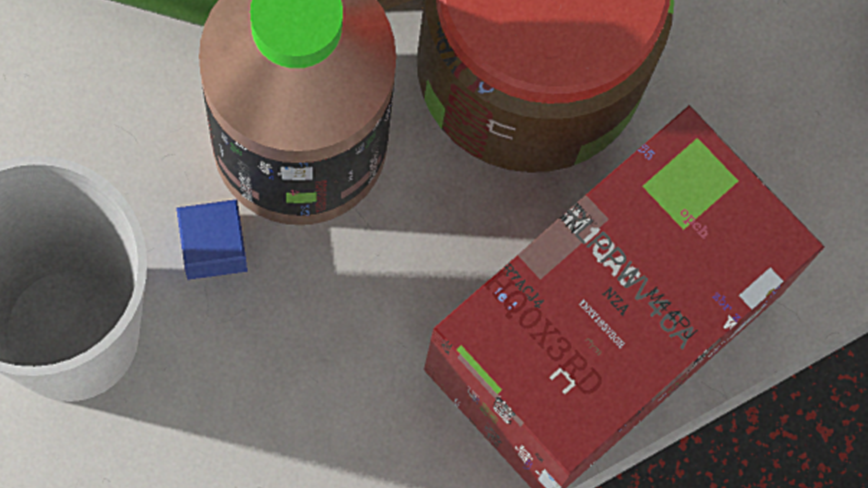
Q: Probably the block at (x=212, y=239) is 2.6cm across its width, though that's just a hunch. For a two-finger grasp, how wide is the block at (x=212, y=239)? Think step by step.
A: Distance from the camera ≈ 86.6 cm
Opposite edges: (182, 243), (242, 235)
Span in the image = √((242 − 182)² + (243 − 235)²) = 61 px
Focal length ≈ 2330 px
Real span = distance from the camera × span in the image / focal length = 86.6 × 61 / 2330 = 2.3 cm
